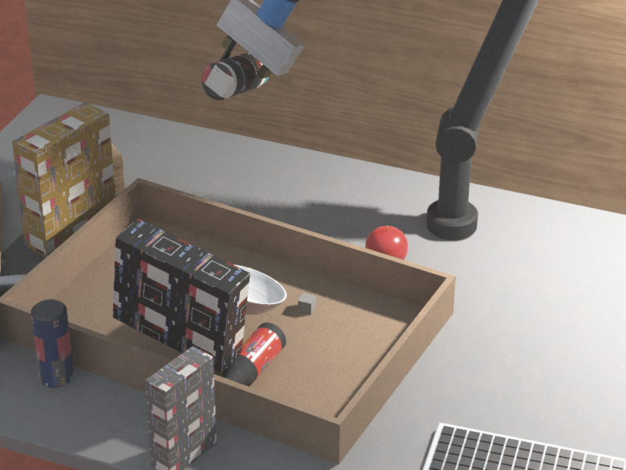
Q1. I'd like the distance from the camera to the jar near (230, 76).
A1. 2.6 m

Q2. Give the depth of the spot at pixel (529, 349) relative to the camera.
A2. 2.49 m

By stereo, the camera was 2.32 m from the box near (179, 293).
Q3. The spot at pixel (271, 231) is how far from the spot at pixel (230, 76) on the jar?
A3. 0.27 m

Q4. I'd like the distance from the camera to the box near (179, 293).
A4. 2.32 m

